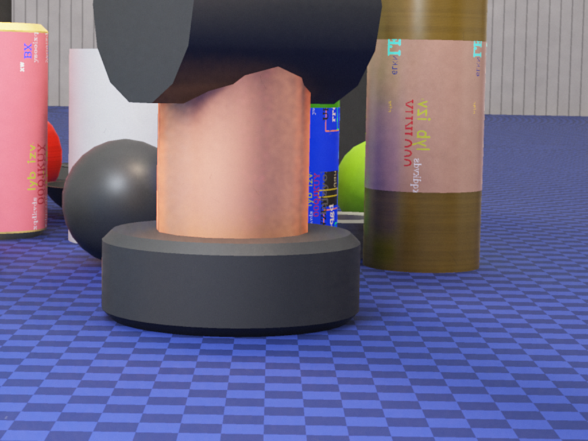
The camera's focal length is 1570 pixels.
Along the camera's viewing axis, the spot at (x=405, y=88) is 77.3 centimeters out.
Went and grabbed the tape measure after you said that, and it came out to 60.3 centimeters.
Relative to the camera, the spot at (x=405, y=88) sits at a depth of 60.3 centimeters.
